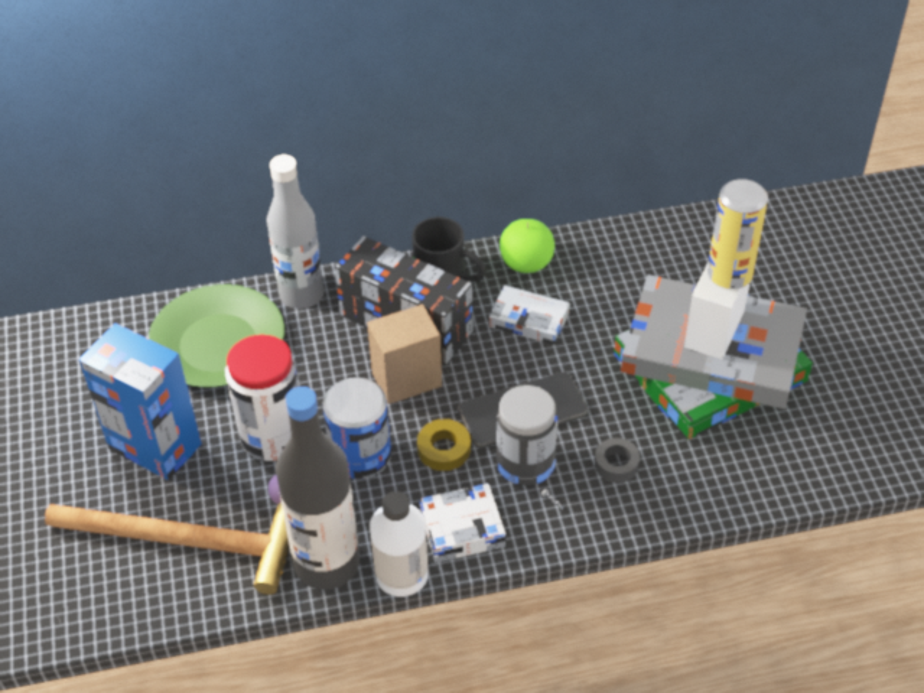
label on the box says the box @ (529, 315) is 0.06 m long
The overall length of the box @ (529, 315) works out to 0.06 m.
